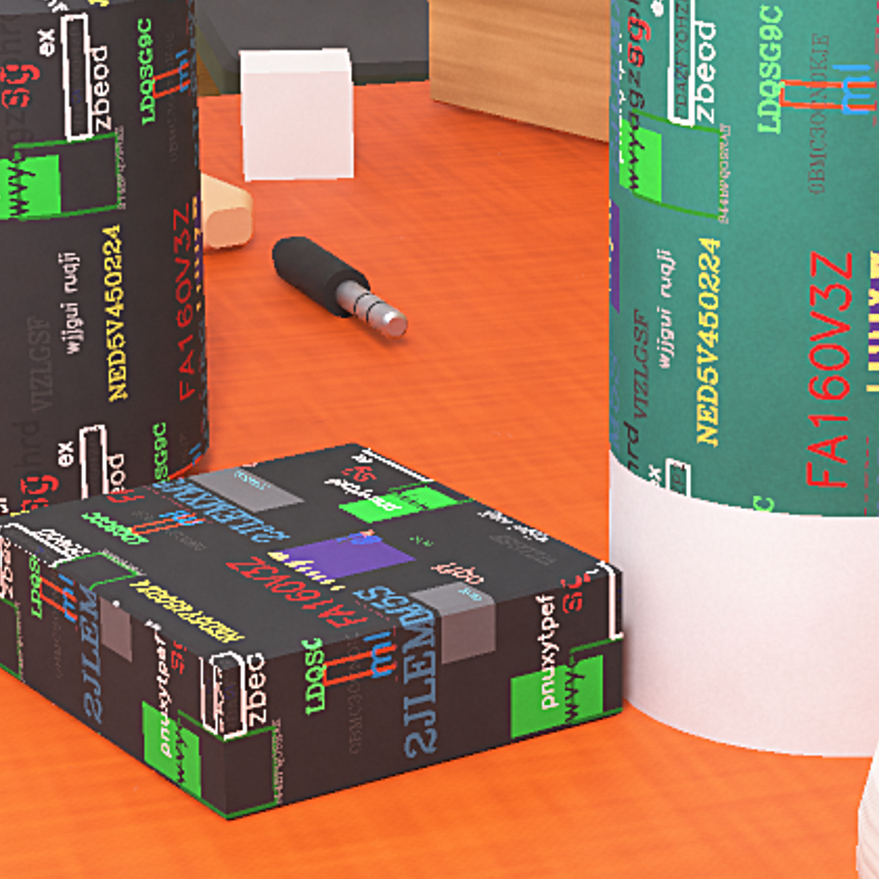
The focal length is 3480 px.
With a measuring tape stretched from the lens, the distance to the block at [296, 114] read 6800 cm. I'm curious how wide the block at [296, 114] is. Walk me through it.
6800 cm can't be right, so I'll go by the picture.
Distance ≈ 91.3 cm
Endpoints: (243, 115), (352, 115)
Size in pixels = 352 - 243 = 109 px
Real size = distance * size in pixels / focal length = 91.3 * 109 / 3480 = 2.9 cm
